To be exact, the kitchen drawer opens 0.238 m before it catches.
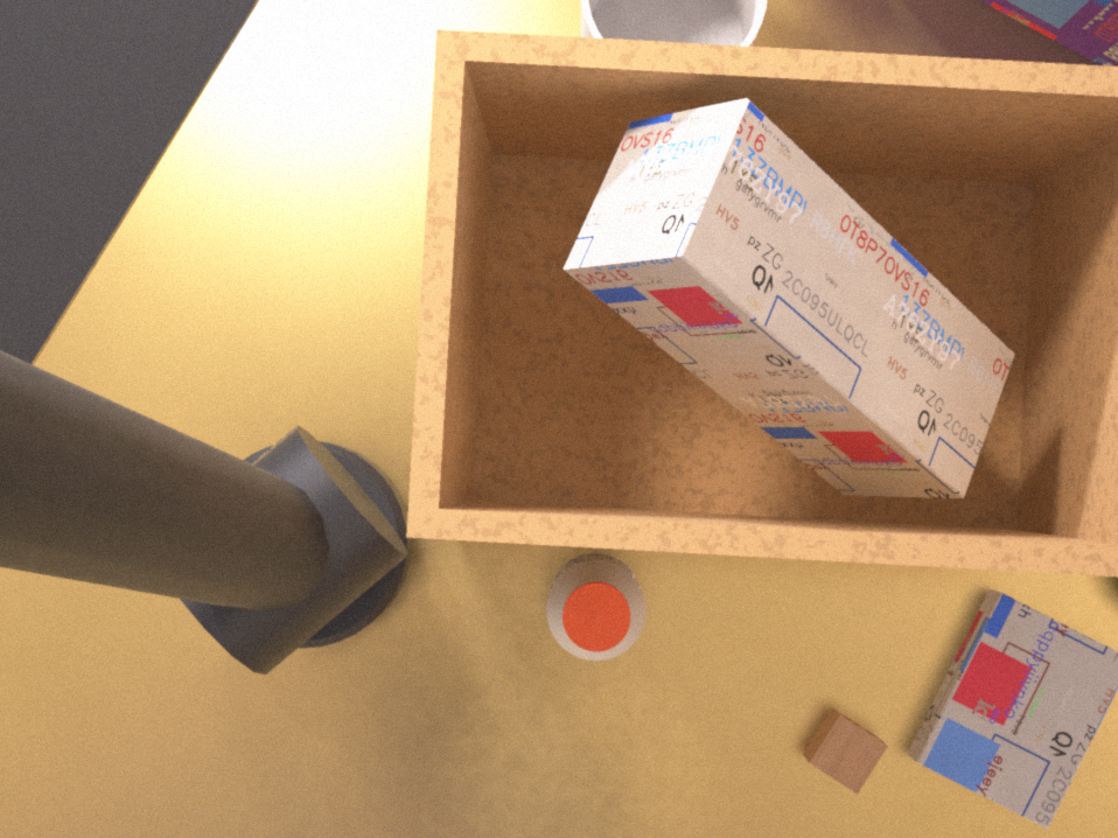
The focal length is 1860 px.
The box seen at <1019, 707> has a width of 0.077 m.
